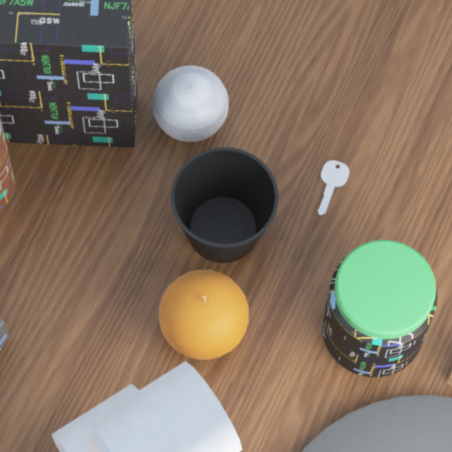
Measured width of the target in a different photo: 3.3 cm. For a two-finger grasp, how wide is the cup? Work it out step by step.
Distance from the camera: about 157.4 cm
Edges: (178, 170), (264, 232)
Size in pixels = sqrt((264 - 178)^2 + (232 - 170)^2) = 106 px
Focal length: about 1860 px
Real size = distance from the camera * size in pixels / focal length = 157.4 * 106 / 1860 = 9.0 cm
